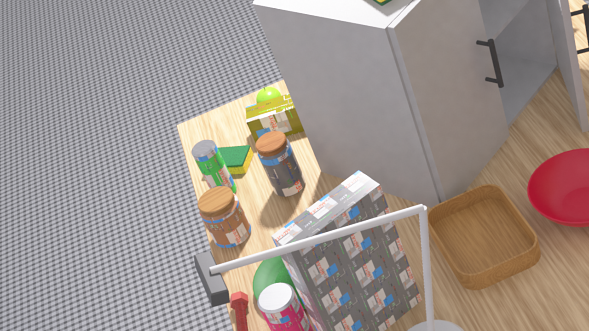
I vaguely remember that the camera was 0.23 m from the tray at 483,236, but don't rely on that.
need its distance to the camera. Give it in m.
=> Around 1.74 m.
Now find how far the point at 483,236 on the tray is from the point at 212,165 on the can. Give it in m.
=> Looks like 0.58 m.
